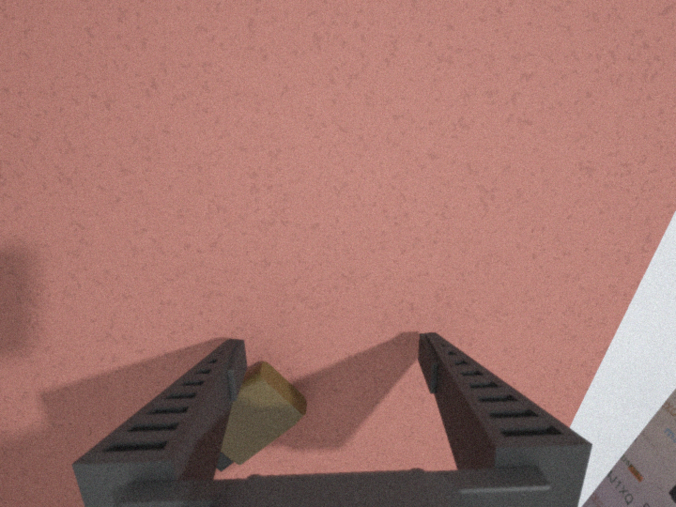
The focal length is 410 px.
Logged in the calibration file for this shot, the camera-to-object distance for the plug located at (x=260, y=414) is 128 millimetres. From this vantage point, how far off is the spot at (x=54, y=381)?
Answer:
Approx. 135 millimetres
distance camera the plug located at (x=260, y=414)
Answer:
128 millimetres
